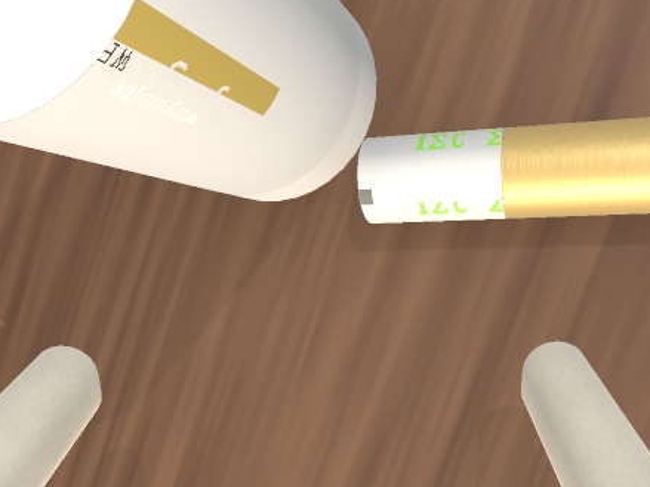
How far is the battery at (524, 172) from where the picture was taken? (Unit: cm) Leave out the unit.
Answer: 14.5
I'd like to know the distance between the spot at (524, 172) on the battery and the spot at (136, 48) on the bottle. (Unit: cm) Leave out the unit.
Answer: 8.5
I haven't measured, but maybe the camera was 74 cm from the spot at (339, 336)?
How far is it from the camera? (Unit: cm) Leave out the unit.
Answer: 18
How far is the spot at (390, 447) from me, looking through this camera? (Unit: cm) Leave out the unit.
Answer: 17.4
